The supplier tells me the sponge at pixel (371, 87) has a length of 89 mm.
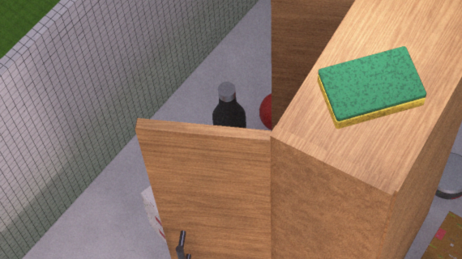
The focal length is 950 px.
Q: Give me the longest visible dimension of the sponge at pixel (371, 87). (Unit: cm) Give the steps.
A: Real size ≈ 8.9 cm (from the question)
No estimate is needed, so the answer is 8.9 cm.
